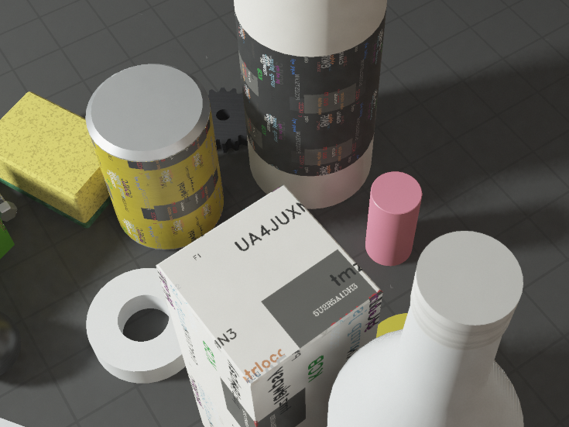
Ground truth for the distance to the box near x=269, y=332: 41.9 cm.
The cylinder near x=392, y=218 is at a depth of 64 cm.
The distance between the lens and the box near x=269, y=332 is 41.9 cm.
